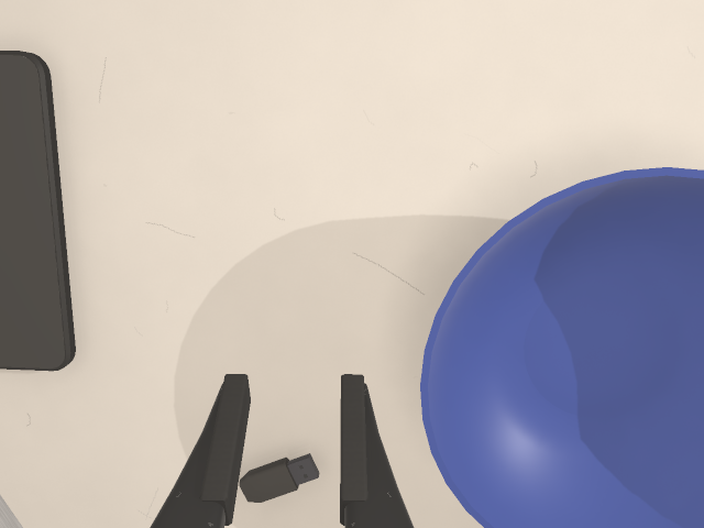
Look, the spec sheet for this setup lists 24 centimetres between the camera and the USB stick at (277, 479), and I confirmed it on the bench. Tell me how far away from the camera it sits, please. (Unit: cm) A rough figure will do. 24
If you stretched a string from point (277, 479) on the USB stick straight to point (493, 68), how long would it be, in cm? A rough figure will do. 17
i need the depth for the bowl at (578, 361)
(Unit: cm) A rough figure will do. 23
